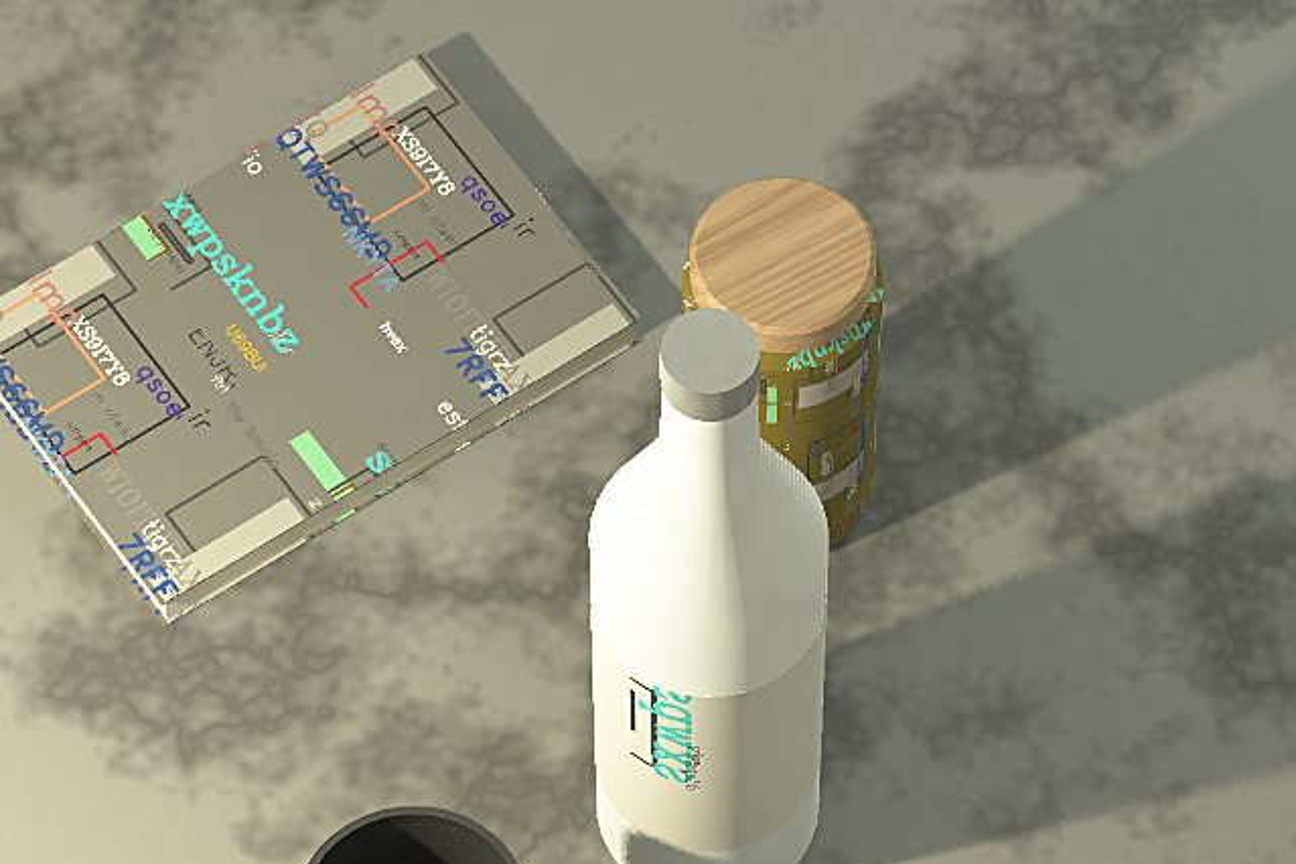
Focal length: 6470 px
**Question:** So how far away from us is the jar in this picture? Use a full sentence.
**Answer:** Relative to the camera, the jar sits at a depth of 2.13 metres.

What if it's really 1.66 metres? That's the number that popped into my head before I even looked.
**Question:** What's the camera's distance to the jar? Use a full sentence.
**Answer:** Relative to the camera, the jar sits at a depth of 2.13 metres.

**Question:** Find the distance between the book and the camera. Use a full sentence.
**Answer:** The book is at a depth of 2.28 metres.

